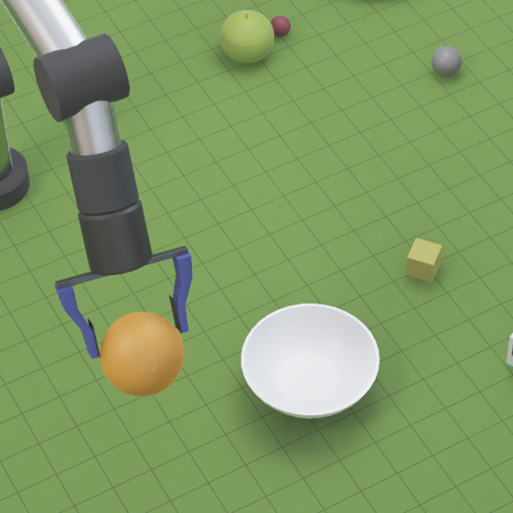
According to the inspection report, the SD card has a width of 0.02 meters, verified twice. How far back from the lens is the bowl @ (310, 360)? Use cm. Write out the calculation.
Actual span ≈ 15.3 cm
Endpoints: (241, 360), (379, 360)
Span in pixels = 379 - 241 = 138 px
Focal length ≈ 1830 px
Depth = focal length * actual span / span in pixels = 1830 * 15.3 / 138 = 202.9 cm
